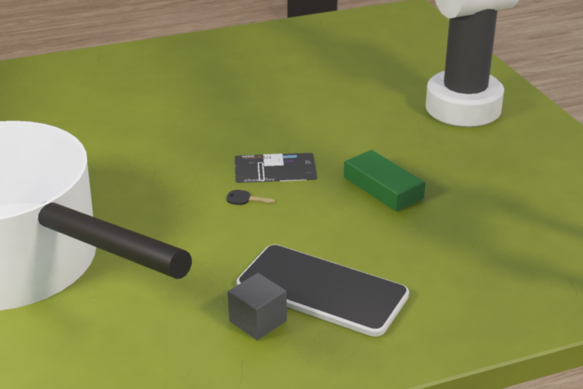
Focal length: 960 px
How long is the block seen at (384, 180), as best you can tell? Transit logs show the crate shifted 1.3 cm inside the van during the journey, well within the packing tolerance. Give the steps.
Depth ≈ 98.3 cm
Edges: (349, 159), (417, 201)
Span in pixels = √((417 - 349)² + (201 - 159)²) = 80 px
True span = depth · span in pixels / focal length = 98.3 · 80 / 960 = 8.2 cm
